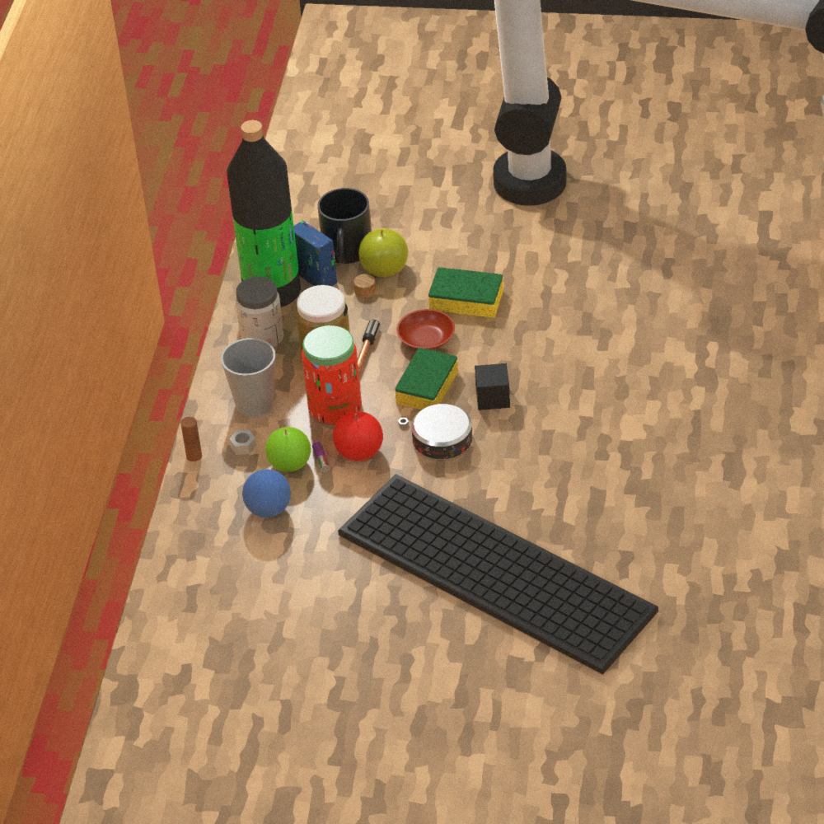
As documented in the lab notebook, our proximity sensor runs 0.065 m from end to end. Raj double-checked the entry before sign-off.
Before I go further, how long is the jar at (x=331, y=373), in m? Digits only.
0.14
